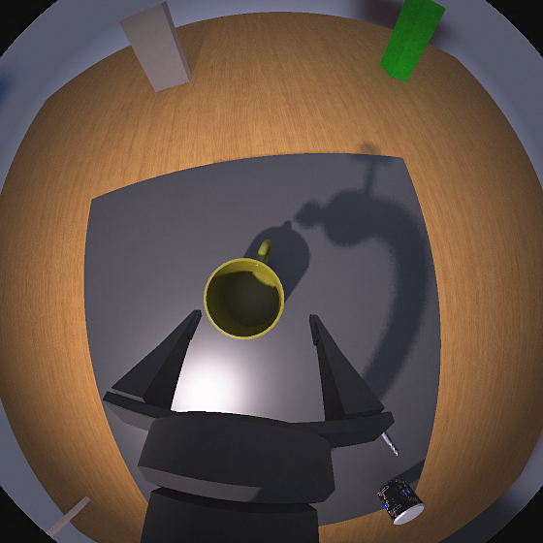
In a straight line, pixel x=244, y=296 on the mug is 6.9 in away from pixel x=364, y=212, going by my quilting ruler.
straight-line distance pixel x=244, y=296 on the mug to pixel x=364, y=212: 6.9 in
